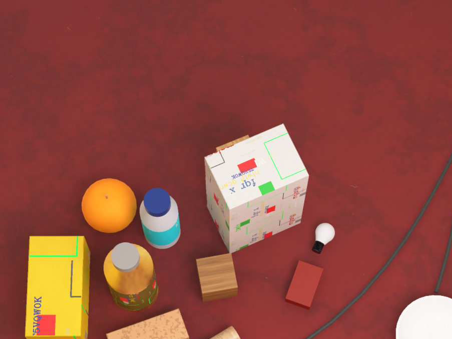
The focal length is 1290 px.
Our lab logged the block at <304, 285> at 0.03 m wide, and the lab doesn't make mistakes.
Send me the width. 0.03 m
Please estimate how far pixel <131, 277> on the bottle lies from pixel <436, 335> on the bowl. 0.37 m
